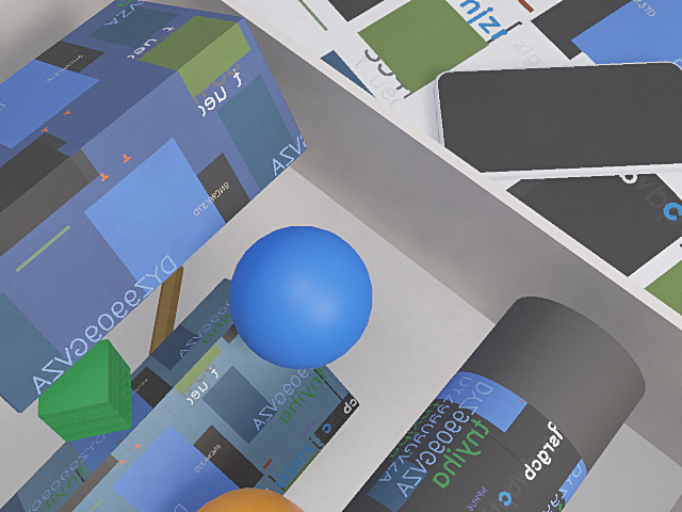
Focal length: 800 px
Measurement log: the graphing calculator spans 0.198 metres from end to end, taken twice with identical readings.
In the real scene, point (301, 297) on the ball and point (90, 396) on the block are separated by 0.089 metres, point to point.
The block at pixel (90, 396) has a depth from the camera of 0.299 metres.
